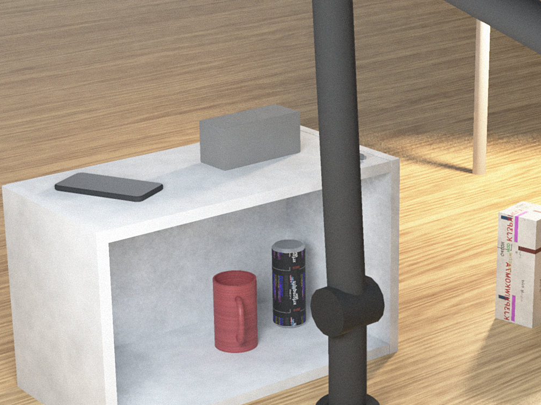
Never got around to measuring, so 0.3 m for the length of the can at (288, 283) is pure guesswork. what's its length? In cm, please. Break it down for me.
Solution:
Depth ≈ 238.6 cm
Edges: (288, 239), (289, 327)
Size in the image = √((289 - 288)² + (327 - 239)²) = 88 px
Focal length ≈ 1510 px
True size = depth × size in the image / focal length = 238.6 × 88 / 1510 = 13.9 cm
